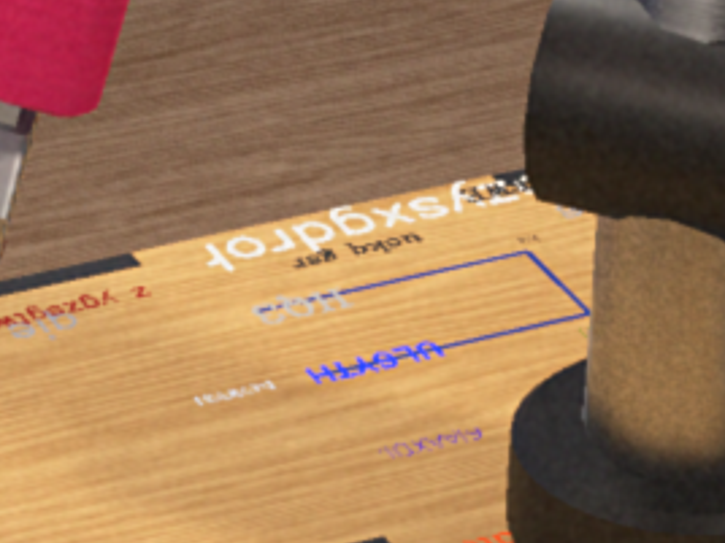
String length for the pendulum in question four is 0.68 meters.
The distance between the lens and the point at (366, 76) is 3.34 meters.
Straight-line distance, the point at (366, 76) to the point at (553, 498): 1.89 meters.
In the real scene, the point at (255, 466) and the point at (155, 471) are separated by 0.03 meters, point to point.
